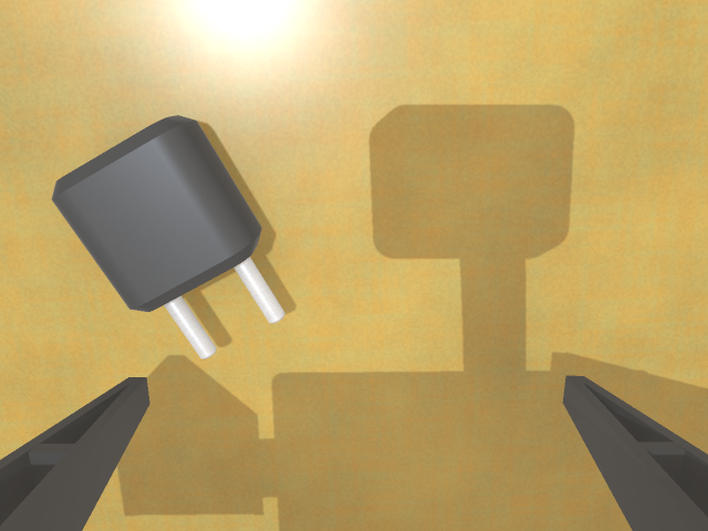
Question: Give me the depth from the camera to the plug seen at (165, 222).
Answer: 11.8 cm

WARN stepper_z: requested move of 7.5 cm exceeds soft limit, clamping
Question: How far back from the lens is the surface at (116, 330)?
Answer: 14.8 cm

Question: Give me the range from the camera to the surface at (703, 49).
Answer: 13 cm

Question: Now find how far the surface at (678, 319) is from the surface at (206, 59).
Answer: 13.3 cm

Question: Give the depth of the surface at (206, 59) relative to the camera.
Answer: 12.9 cm

